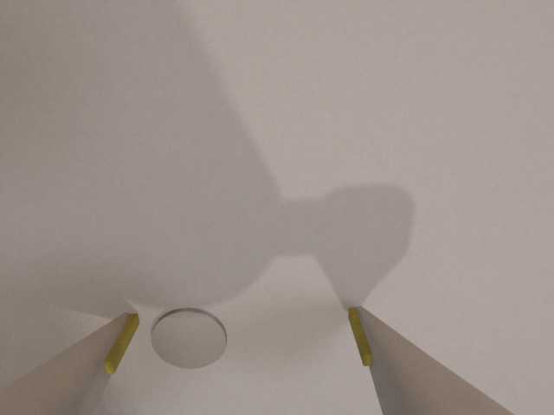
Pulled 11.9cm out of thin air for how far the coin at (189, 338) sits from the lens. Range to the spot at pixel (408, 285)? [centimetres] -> It's roughly 11.6cm from the lens.
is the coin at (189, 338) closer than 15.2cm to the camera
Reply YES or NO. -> YES.
